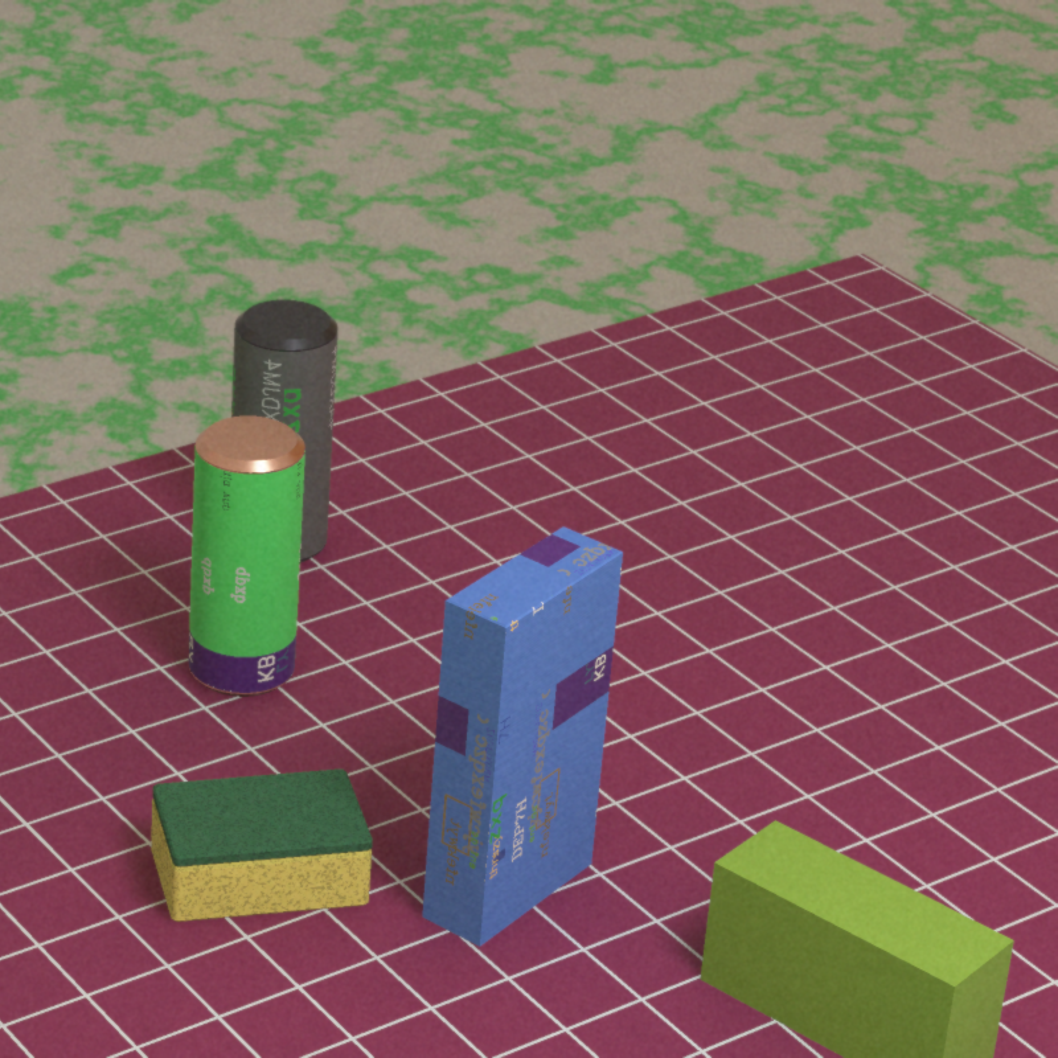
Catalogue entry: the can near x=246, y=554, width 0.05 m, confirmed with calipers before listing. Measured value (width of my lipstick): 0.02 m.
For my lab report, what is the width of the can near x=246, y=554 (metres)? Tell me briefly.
0.05 m
